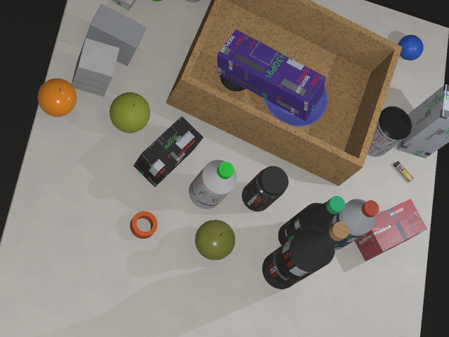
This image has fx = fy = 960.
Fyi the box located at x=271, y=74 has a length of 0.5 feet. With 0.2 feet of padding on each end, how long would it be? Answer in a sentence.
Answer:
Going by the figure you gave, it's 0.9 feet.
